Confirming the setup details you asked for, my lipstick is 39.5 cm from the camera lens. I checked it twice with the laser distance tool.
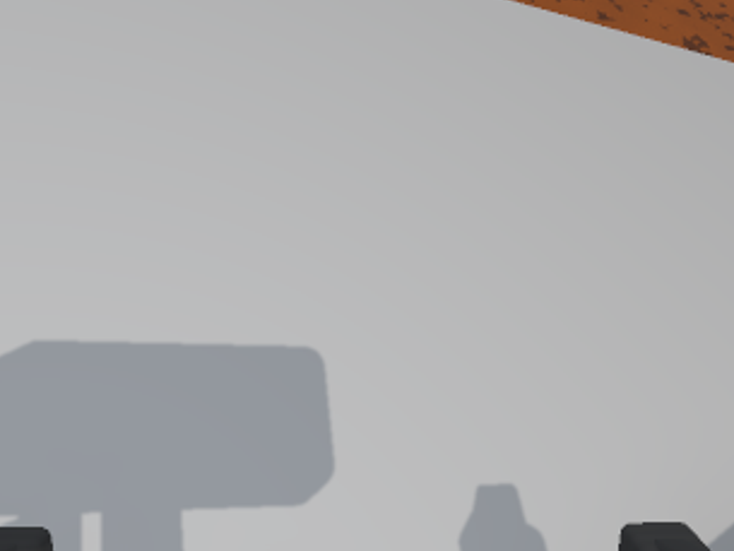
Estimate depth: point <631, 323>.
19.2 cm
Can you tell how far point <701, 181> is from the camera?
23.7 cm
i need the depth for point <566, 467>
16.1 cm
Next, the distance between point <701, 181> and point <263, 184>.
15.6 cm
